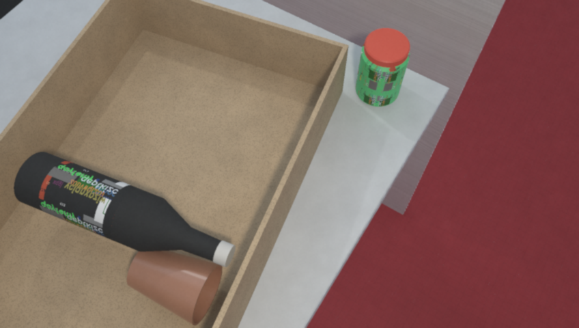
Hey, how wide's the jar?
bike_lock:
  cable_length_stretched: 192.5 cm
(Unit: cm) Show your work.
Depth ≈ 81.2 cm
Endpoints: (360, 60), (404, 73)
Span in the image = √((404 − 360)² + (73 − 60)²) = 46 px
Focal length ≈ 520 px
Real span = depth × span in the image / focal length = 81.2 × 46 / 520 = 7.2 cm
